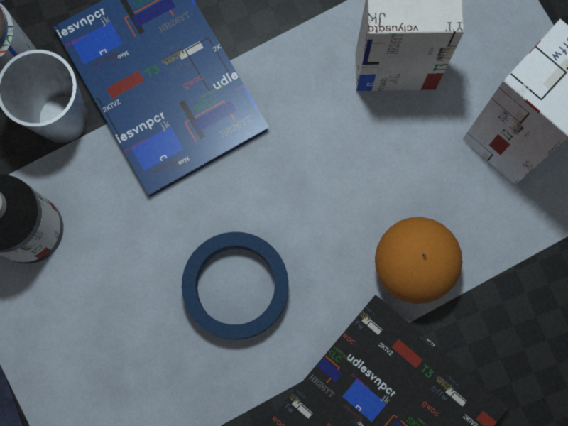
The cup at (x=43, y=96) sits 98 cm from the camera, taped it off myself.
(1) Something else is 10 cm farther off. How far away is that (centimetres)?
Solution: 108 cm
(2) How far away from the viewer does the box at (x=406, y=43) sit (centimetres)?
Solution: 86 cm
